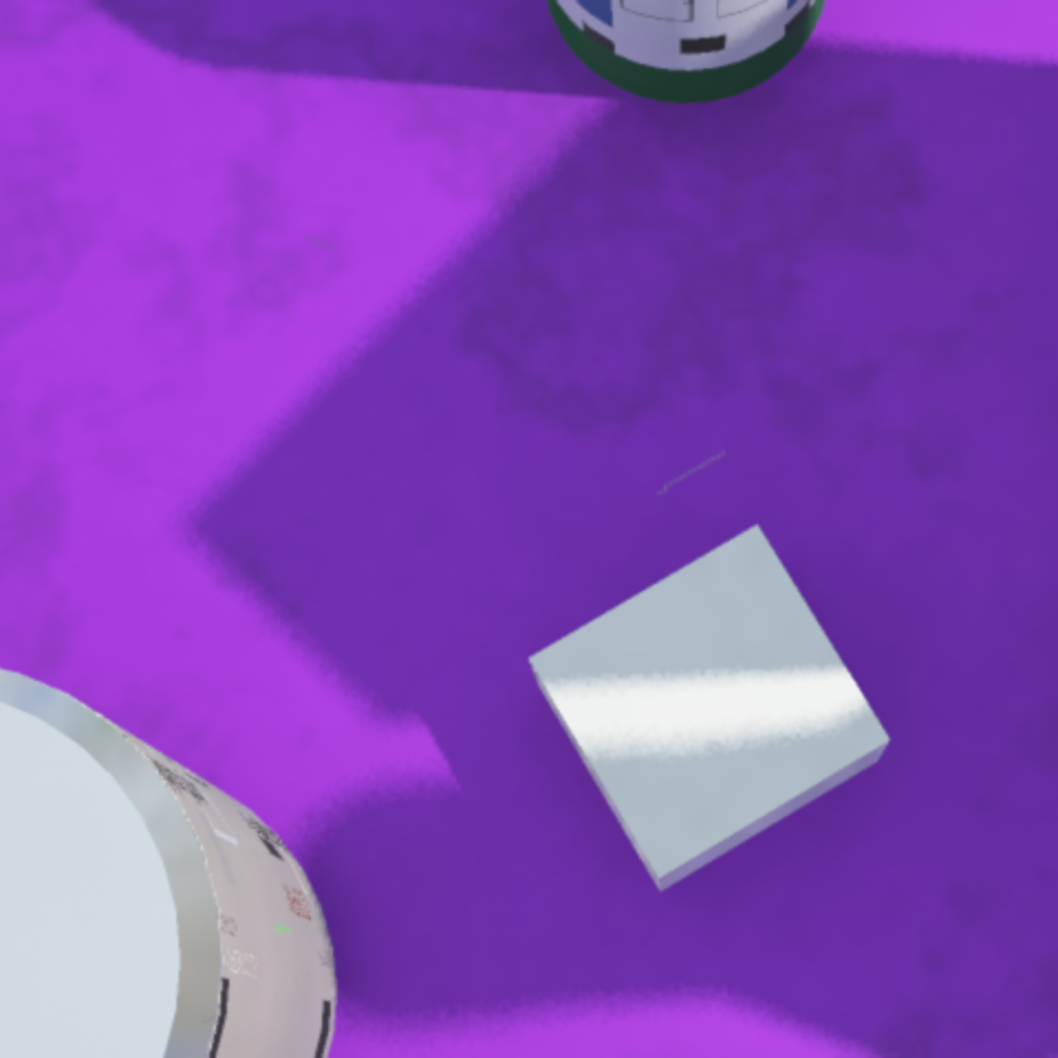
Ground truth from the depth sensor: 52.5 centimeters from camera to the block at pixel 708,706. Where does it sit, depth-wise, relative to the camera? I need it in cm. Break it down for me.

Depth ≈ 52.5 cm (your figure)
So the depth is 52.5 cm.
